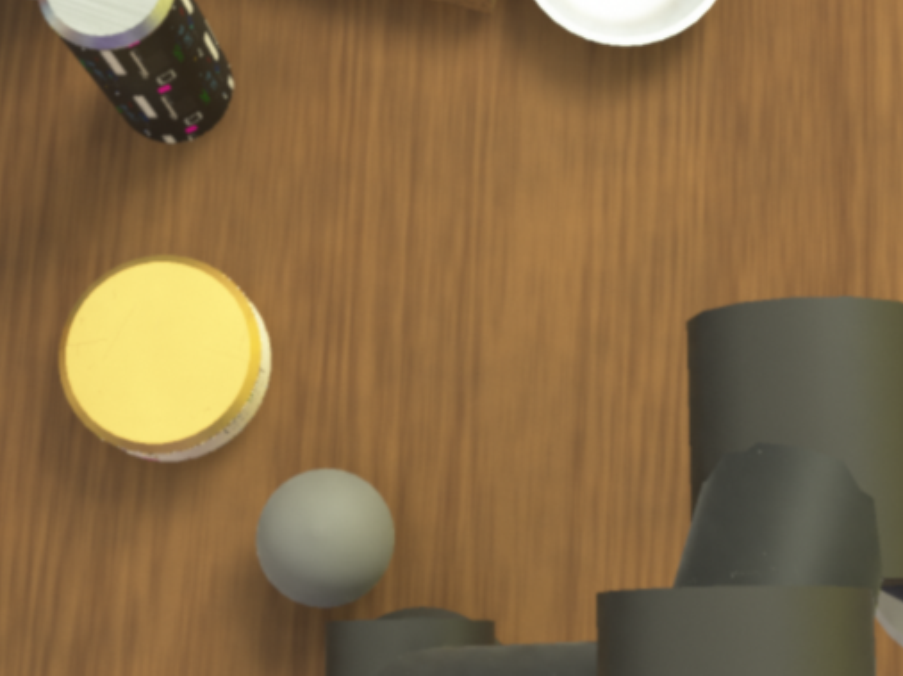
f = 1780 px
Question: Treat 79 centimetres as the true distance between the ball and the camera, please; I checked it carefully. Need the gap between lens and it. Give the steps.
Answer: Depth = 79.0 cm (as stated)
No estimate is needed, so the answer is 79.0 cm.
